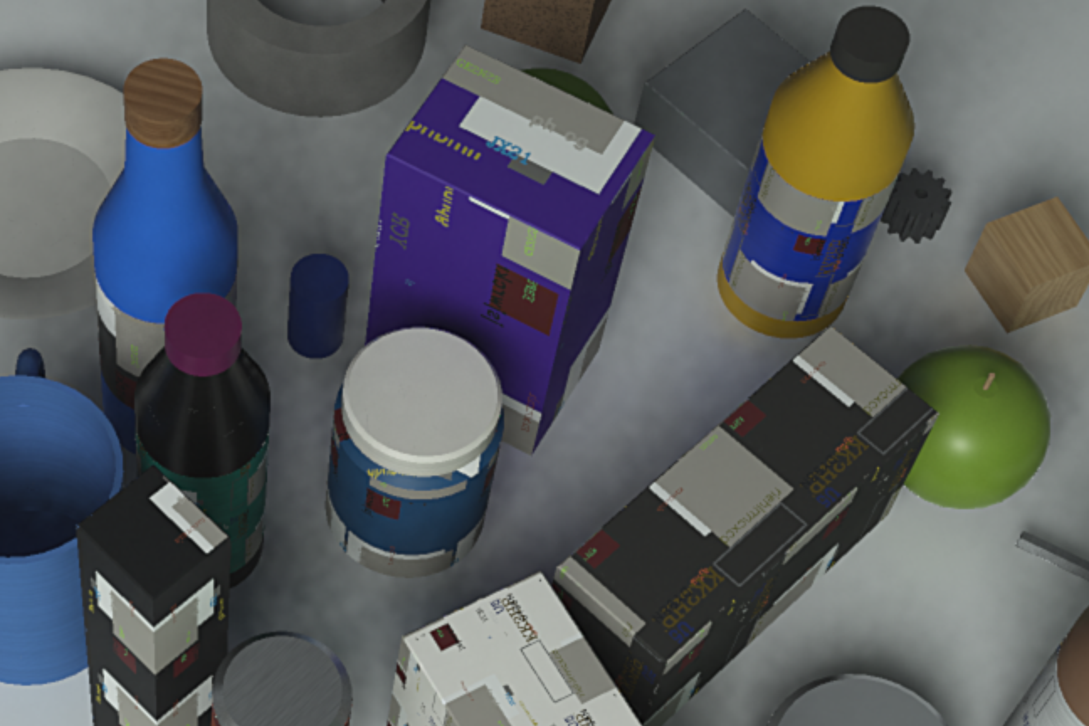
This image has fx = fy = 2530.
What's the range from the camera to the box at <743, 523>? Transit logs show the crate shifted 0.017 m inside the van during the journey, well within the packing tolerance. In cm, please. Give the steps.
Actual size ≈ 17.7 cm
Opposite edges: (598, 656), (896, 378)
Size in pixels = √((896 − 598)² + (656 − 378)²) = 408 px
Distance = focal length × actual size / size in pixels = 2530 × 17.7 / 408 = 109.8 cm
